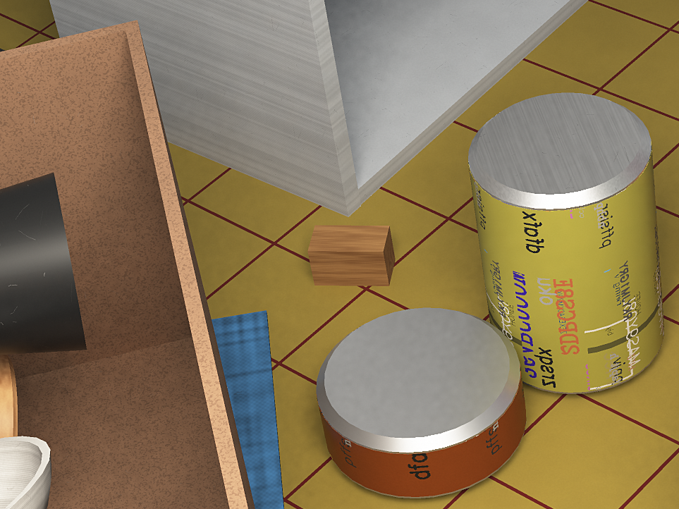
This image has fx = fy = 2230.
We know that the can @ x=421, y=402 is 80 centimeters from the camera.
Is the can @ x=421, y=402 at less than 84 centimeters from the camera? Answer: yes
